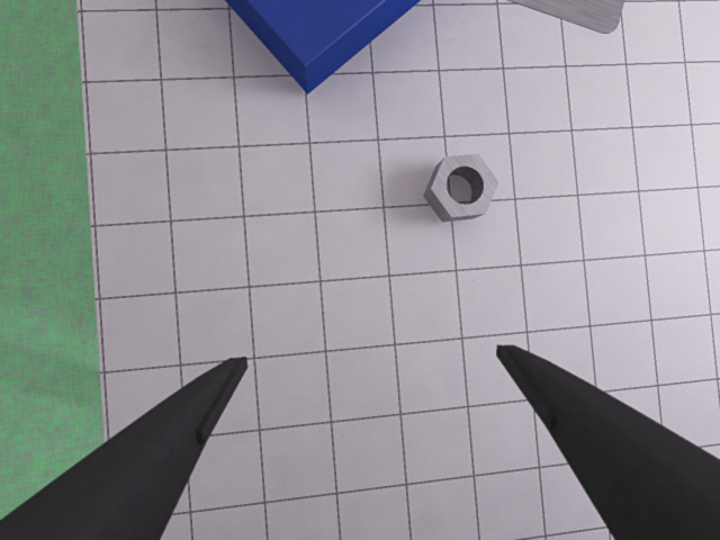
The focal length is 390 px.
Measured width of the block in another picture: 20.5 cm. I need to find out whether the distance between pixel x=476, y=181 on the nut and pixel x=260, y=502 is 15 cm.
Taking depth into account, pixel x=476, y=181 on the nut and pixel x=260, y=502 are 24.9 cm apart.
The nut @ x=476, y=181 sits 25.5 cm from the camera.
